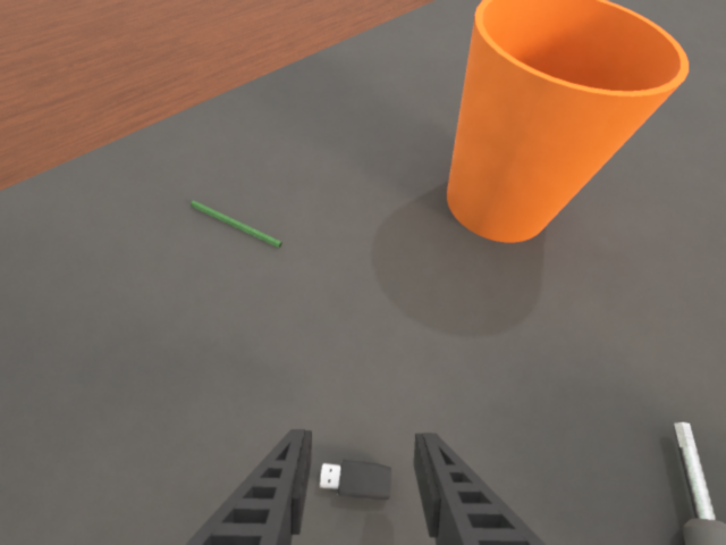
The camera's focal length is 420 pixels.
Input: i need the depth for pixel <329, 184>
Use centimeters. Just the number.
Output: 25
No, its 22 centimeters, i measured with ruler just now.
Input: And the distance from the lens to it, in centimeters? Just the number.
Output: 22
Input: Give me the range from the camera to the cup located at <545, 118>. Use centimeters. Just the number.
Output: 14
